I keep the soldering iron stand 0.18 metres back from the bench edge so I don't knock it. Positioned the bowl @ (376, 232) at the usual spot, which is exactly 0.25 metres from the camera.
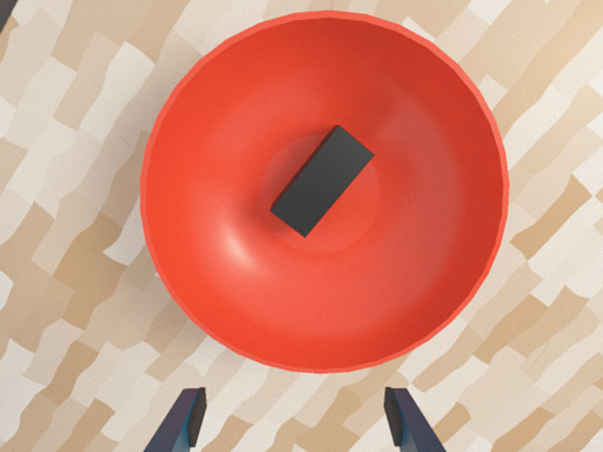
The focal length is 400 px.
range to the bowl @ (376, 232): 0.25 metres
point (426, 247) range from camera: 0.24 metres
